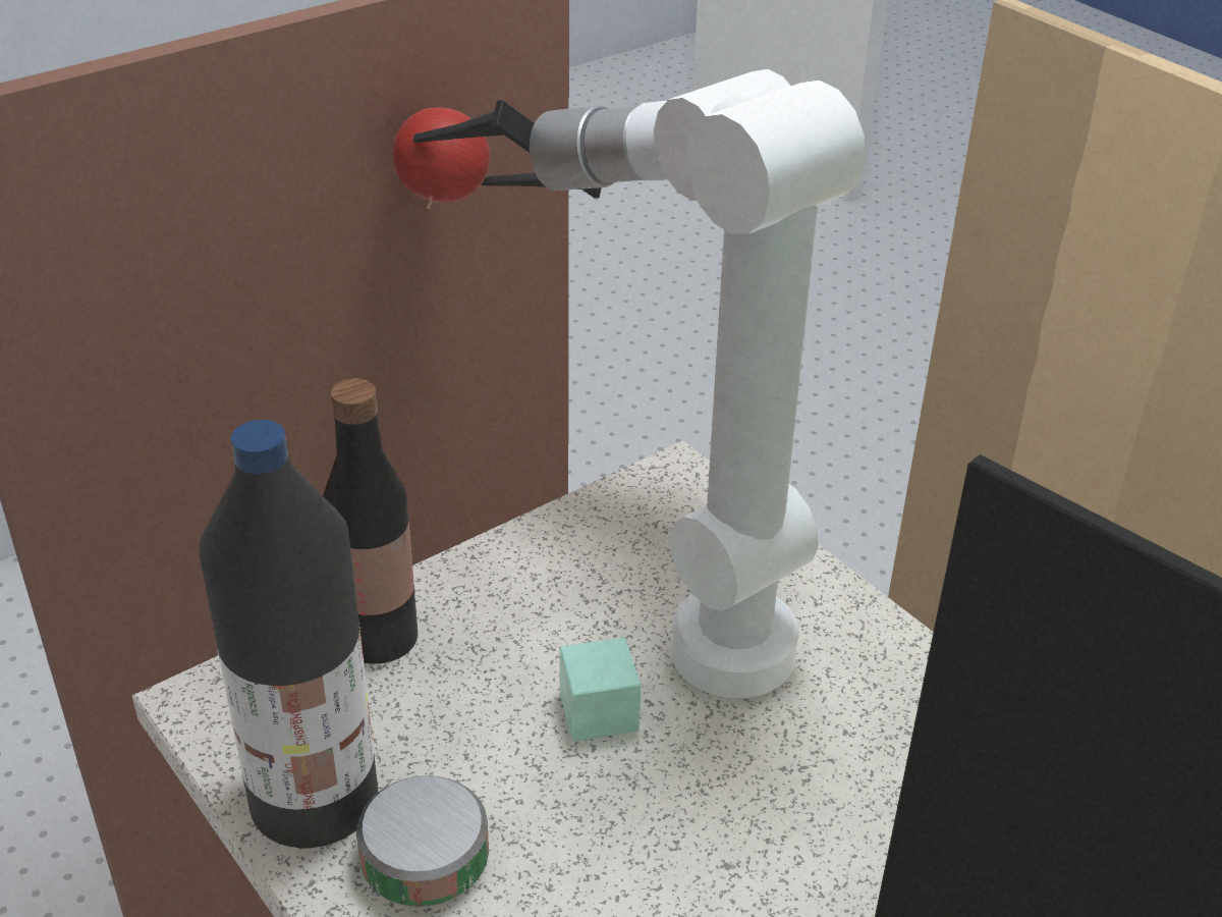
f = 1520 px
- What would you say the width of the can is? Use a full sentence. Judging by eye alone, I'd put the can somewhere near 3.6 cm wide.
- The can has a width of 8.3 cm.
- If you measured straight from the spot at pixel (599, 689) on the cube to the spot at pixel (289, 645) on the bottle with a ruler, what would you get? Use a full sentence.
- The direct distance between the spot at pixel (599, 689) on the cube and the spot at pixel (289, 645) on the bottle works out to 25.1 cm.
